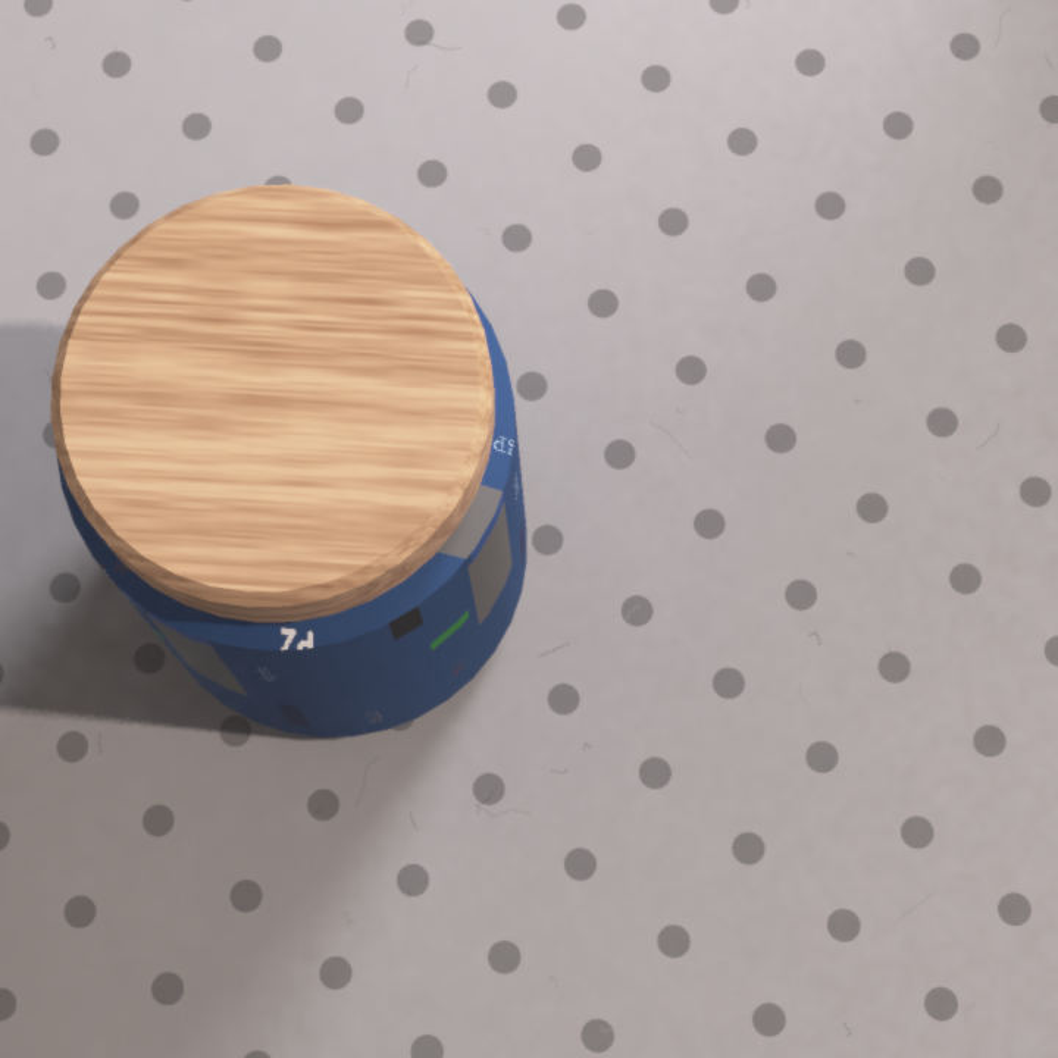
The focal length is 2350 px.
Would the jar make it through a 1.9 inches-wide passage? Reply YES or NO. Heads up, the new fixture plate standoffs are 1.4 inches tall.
NO.

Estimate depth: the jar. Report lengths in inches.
14.6 inches.

